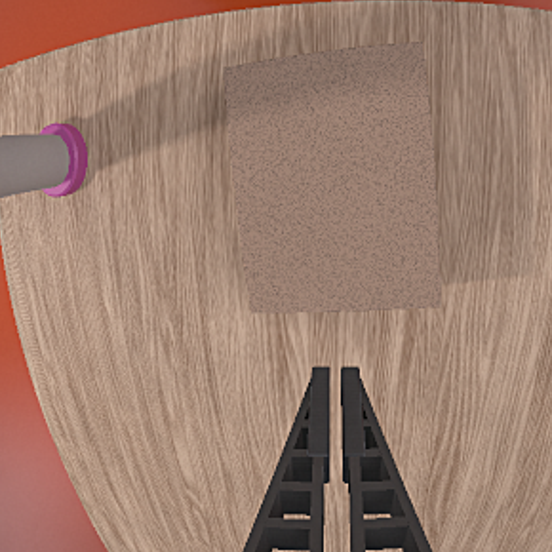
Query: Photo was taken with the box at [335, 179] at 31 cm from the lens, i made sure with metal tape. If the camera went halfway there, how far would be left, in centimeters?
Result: 15.5 cm
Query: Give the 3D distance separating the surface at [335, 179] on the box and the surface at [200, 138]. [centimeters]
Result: 16.2 cm
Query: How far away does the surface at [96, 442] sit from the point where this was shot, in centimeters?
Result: 59.8 cm
